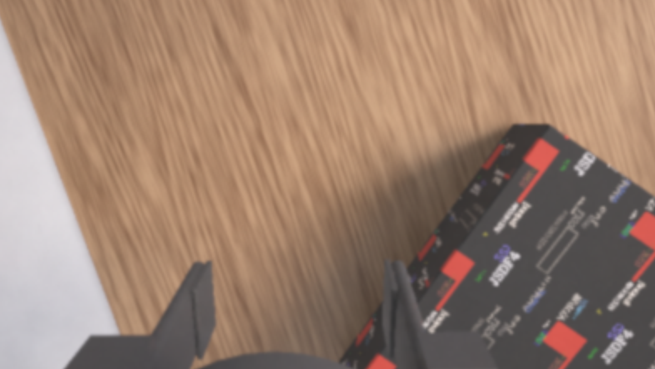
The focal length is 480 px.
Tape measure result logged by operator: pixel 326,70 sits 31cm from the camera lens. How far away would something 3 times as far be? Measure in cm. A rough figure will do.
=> It works out to 93cm.
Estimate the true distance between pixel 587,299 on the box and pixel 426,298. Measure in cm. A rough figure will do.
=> Straight line: 8cm.
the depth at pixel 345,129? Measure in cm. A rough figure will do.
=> The depth is 31cm.
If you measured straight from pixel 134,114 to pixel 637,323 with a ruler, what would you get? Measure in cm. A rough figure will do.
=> I get 32cm.
